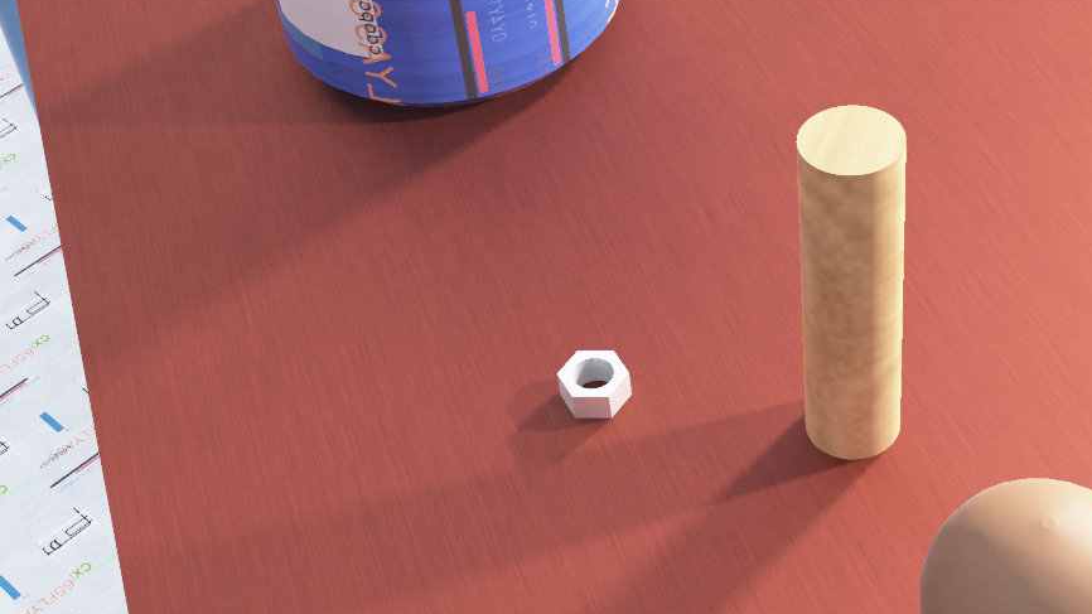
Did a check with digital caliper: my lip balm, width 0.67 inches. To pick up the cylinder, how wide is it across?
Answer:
around 0.7 inches
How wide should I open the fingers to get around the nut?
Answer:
around 0.6 inches
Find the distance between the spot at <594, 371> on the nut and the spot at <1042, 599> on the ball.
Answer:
around 4.7 inches
